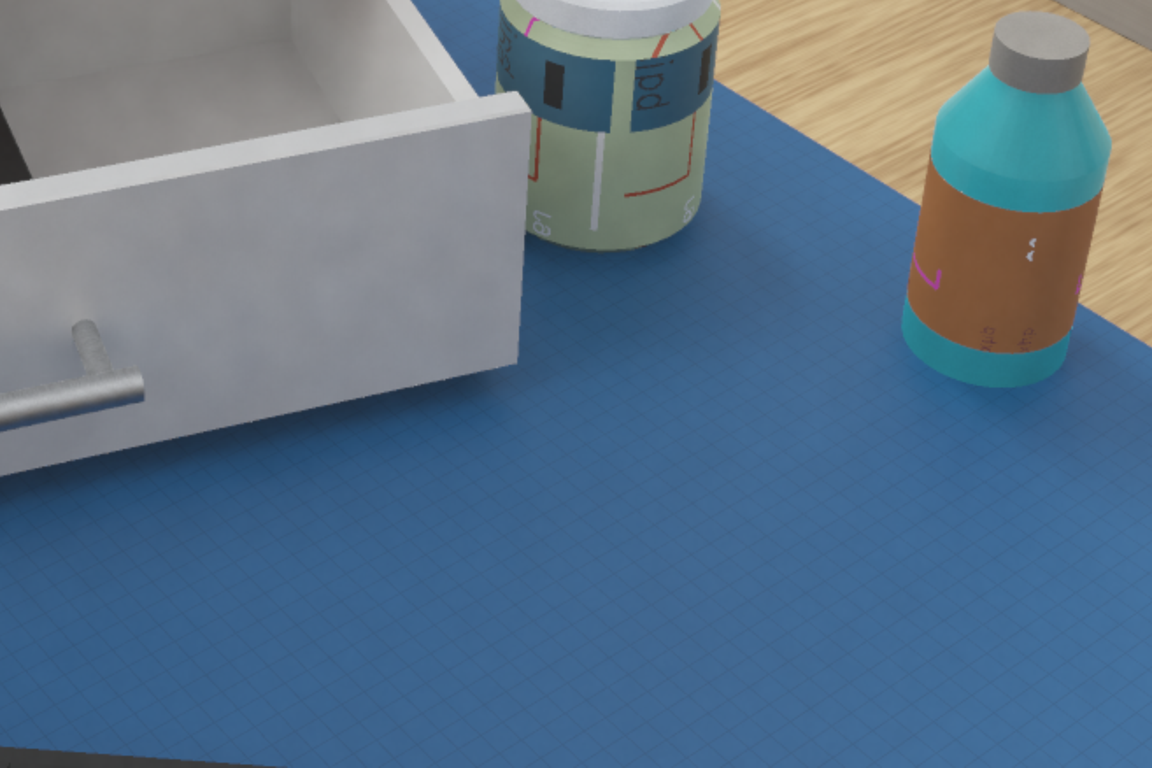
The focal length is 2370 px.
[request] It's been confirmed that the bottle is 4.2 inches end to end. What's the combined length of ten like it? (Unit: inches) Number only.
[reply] 42
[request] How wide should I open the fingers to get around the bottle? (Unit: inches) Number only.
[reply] 1.8
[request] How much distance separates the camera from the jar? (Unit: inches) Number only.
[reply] 26.2
